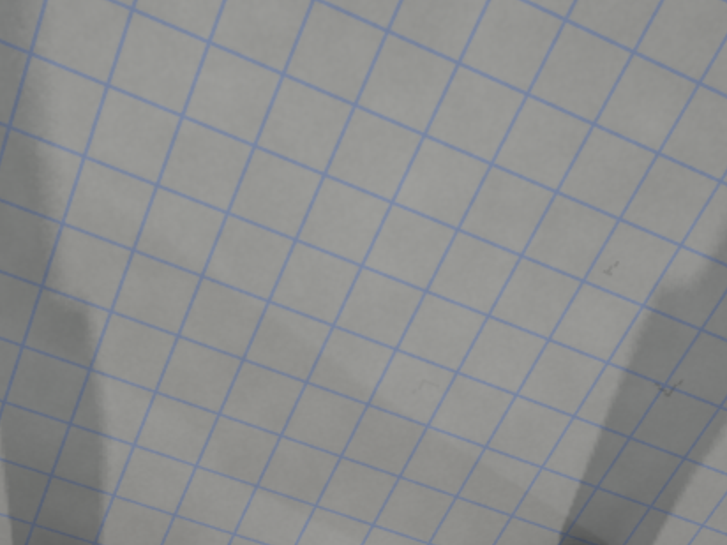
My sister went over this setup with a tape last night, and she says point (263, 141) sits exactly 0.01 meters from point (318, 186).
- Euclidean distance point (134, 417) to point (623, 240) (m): 0.08
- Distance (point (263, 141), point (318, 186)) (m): 0.01
